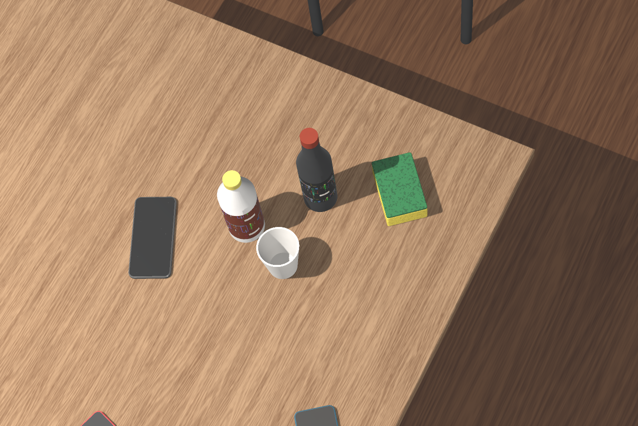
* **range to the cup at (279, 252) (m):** 2.31
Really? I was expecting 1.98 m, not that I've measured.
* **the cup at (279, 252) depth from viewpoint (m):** 2.31
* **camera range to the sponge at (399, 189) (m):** 2.31
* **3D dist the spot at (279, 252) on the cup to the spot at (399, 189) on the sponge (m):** 0.23
